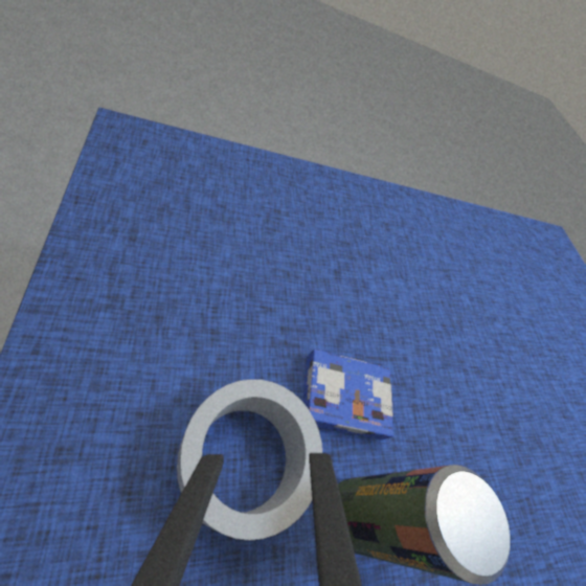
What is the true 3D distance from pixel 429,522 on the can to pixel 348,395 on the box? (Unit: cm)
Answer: ~14.6 cm
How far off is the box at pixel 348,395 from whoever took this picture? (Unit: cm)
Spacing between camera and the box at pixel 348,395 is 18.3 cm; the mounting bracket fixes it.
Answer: 18.3 cm
